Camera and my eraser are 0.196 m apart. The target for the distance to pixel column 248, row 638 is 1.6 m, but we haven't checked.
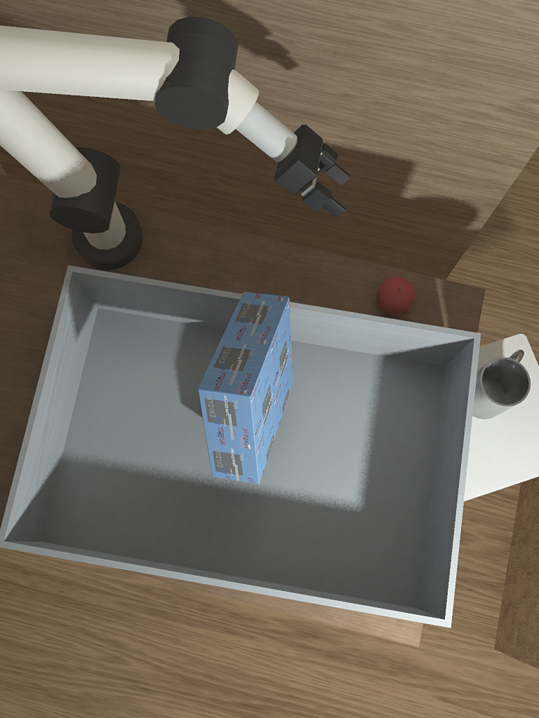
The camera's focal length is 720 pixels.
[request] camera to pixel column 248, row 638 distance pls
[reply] about 1.69 m
